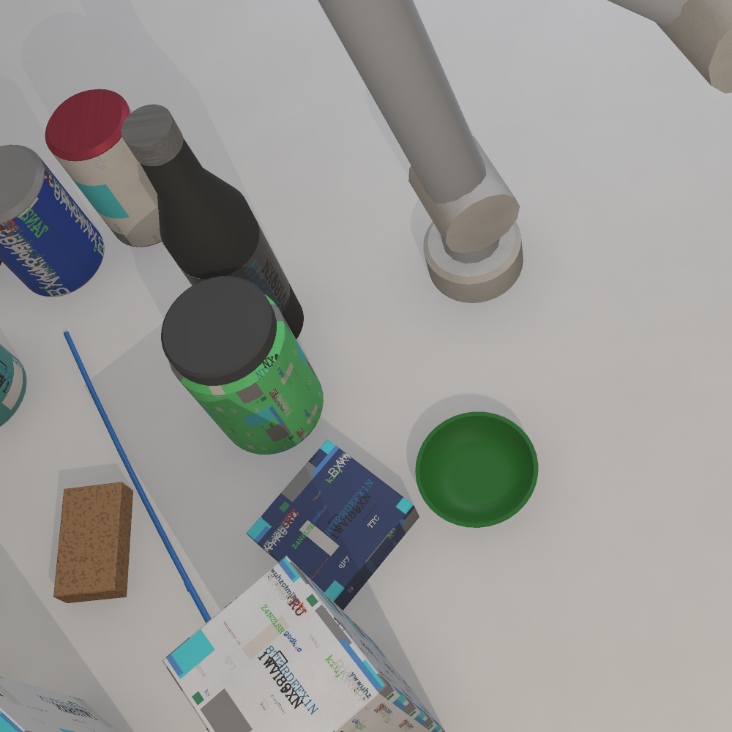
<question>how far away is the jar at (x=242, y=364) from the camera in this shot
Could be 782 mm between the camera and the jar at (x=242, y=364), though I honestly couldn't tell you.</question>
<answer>~573 mm.</answer>
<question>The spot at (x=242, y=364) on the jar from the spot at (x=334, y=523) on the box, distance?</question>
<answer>~127 mm.</answer>
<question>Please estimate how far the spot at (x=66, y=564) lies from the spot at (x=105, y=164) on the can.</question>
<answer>~285 mm.</answer>
